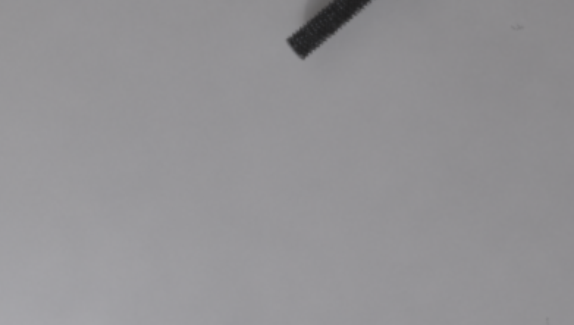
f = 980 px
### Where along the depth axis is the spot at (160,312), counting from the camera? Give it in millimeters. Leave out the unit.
224

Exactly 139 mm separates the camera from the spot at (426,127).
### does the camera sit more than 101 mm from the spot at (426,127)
Yep

